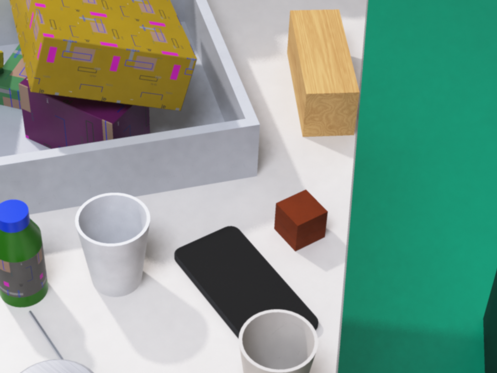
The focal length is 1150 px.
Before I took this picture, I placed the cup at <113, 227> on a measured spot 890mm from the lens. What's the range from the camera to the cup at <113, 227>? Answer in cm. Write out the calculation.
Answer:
Depth = 89.0 cm (from the question)
So the depth is 89.0 cm.
